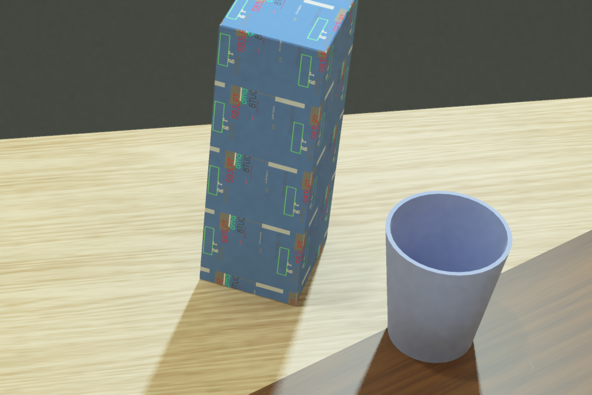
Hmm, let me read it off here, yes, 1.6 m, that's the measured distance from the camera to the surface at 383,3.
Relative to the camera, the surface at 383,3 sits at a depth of 1.6 m.
